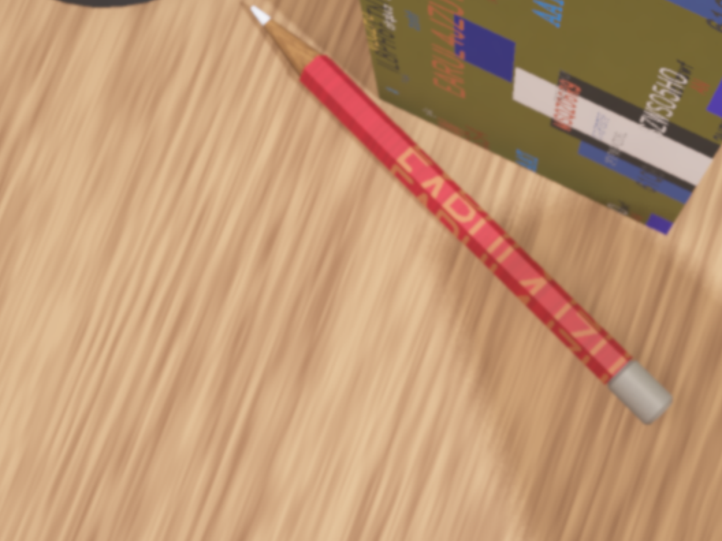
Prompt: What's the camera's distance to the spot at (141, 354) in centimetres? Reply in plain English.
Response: The depth is 33.1 cm.

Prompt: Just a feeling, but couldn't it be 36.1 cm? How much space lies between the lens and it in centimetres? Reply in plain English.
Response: I'd estimate 33.1 cm.

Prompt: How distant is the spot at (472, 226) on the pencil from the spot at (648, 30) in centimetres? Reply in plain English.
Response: About 10.4 cm apart.

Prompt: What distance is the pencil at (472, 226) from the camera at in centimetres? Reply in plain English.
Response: 32.3 cm, roughly.

